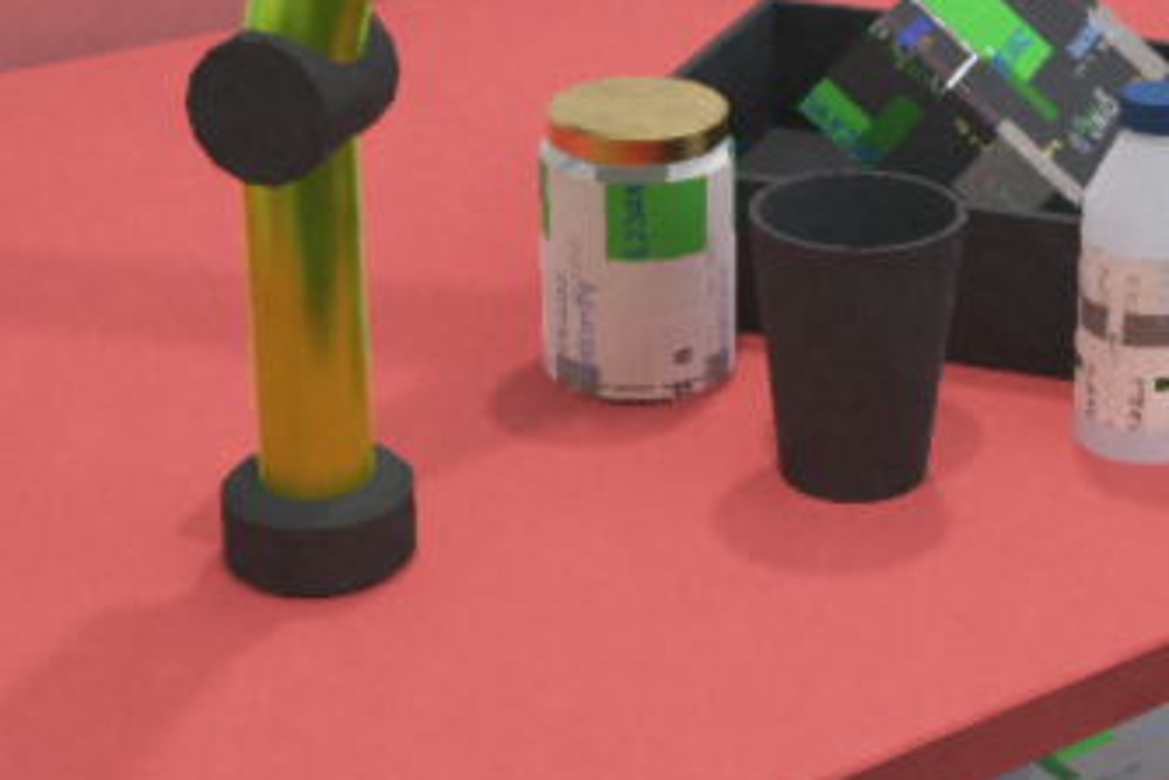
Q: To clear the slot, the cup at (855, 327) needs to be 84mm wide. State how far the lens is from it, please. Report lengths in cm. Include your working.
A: True size ≈ 7.1 cm
Edge pixels: (764, 337), (946, 337)
Apparent size = 946 - 764 = 182 px
Focal length ≈ 2790 px
Depth = focal length × true size / apparent size = 2790 × 7.1 / 182 = 108.8 cm
